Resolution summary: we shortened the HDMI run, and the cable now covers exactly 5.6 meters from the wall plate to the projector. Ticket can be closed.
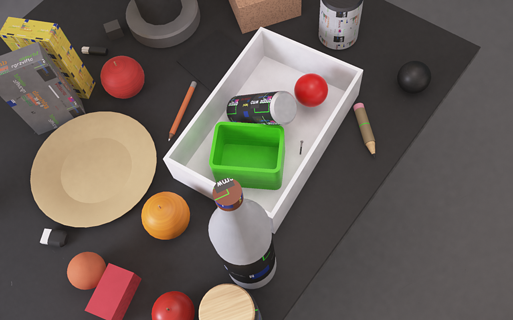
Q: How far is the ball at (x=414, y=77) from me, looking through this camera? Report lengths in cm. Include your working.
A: Actual size: about 5.5 cm
Edge pixels: (397, 77), (431, 77)
Size in pixels = 431 - 397 = 34 px
Focal length: about 490 px
Depth = focal length * actual size / size in pixels = 490 * 5.5 / 34 = 79.3 cm
